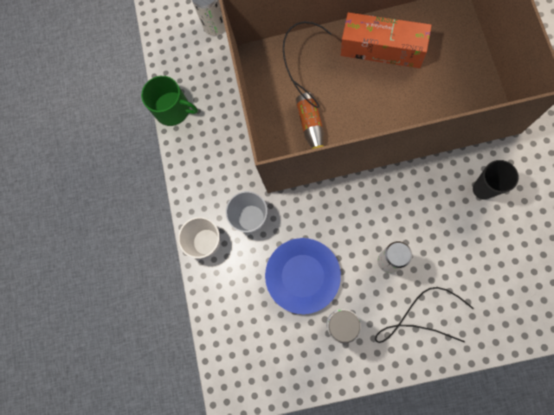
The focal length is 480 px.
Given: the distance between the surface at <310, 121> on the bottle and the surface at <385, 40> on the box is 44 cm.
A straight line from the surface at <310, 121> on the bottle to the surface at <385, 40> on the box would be 44 cm long.
